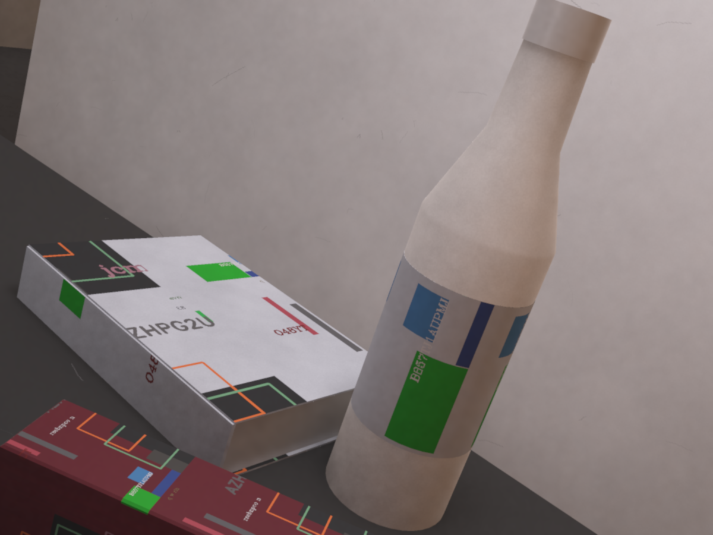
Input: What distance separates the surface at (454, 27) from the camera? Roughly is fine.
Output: 66 centimetres
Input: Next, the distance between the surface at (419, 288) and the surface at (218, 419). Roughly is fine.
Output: 10 centimetres
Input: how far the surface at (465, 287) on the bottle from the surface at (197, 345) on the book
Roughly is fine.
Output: 14 centimetres
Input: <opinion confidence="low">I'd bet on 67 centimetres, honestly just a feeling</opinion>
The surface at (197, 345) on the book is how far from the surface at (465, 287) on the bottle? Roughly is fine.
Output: 14 centimetres
